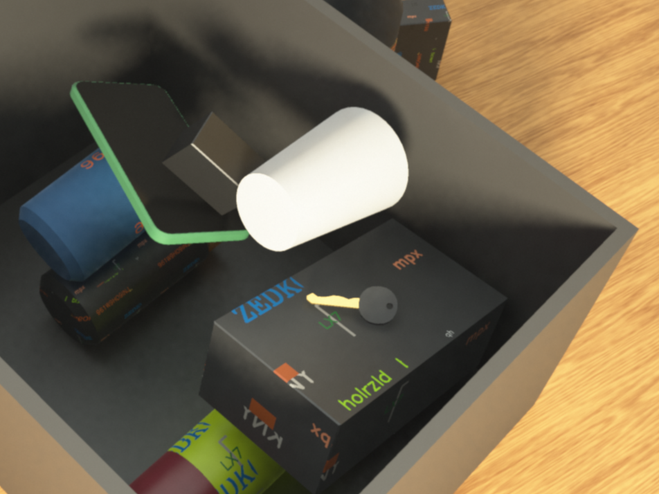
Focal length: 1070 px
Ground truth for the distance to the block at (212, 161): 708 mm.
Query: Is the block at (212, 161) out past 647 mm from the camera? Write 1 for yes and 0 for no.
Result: 1
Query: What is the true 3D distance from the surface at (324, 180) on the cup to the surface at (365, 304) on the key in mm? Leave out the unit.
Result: 100
